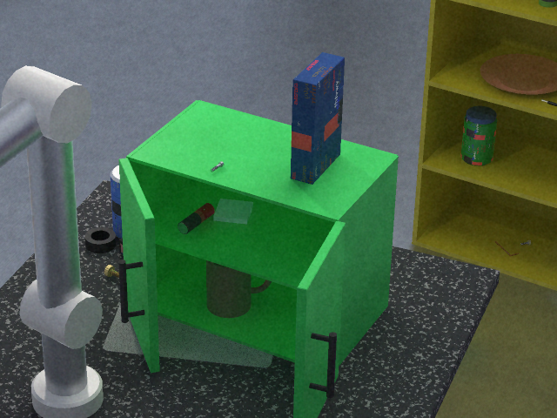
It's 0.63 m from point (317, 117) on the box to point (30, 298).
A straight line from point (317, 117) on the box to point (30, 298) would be 0.63 m long.
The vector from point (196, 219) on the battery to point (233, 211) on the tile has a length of 0.09 m.
